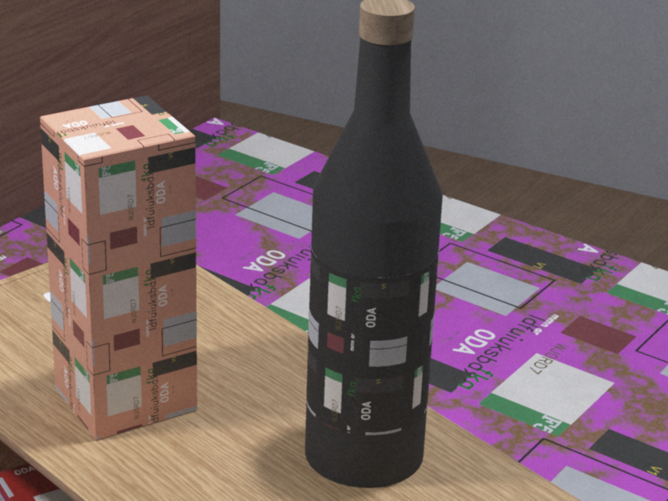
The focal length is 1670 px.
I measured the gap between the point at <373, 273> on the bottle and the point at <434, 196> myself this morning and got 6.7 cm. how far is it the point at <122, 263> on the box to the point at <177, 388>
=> 13 cm
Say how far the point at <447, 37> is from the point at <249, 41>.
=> 65.2 cm
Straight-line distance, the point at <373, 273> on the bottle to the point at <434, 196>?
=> 6.7 cm
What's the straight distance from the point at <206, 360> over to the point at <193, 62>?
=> 121.8 cm
